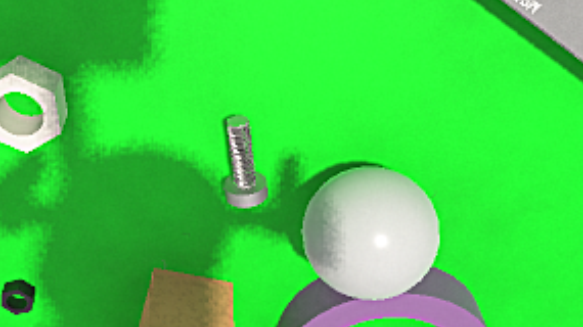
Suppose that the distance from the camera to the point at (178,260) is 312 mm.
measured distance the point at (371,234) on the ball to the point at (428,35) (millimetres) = 73
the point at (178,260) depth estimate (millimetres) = 312
